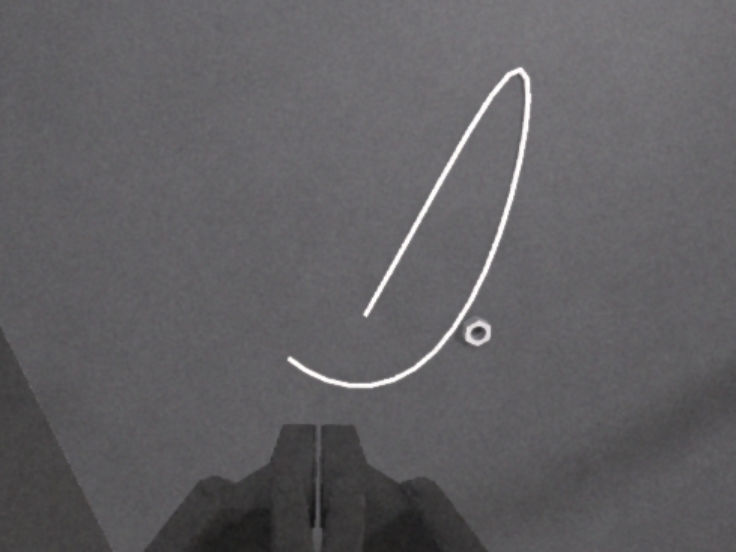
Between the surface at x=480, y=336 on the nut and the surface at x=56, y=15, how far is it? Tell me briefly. That's roughly 36.8 centimetres.
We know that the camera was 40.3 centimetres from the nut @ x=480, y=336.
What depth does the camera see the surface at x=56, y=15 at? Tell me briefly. 30.5 centimetres from the camera.
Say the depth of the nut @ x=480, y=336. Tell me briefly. The depth is 40.3 centimetres.
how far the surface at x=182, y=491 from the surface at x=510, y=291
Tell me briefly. 32.9 centimetres
